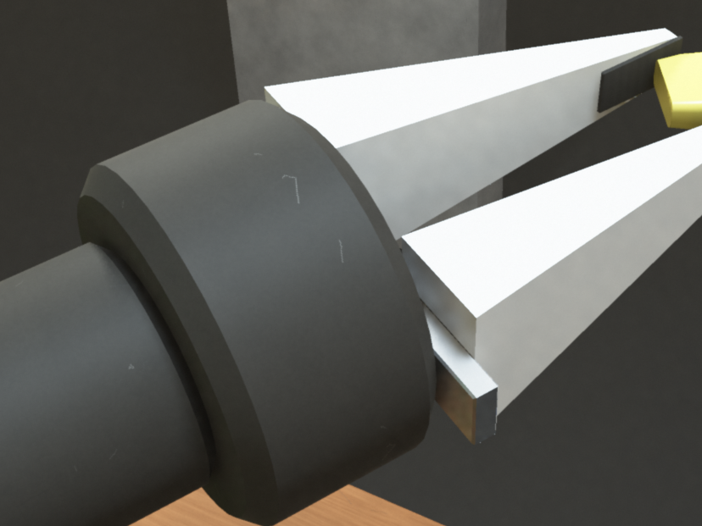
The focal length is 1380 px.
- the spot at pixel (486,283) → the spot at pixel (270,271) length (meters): 0.045
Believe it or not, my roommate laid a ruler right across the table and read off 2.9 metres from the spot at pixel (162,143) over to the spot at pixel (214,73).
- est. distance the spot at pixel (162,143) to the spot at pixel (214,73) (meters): 2.9
